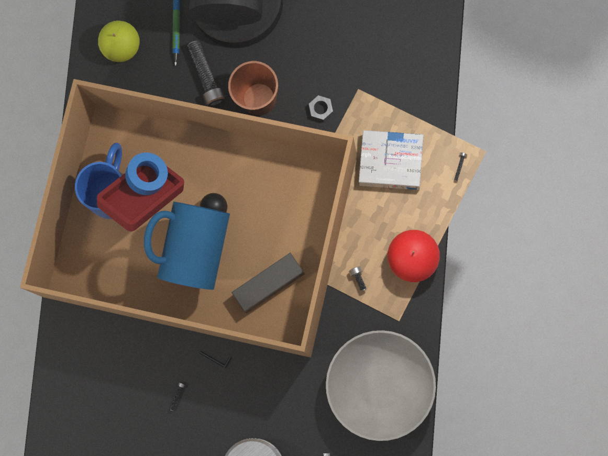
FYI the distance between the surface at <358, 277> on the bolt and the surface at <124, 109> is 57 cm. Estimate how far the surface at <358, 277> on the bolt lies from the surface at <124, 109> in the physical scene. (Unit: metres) 0.57 meters
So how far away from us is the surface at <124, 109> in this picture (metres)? 2.72 meters
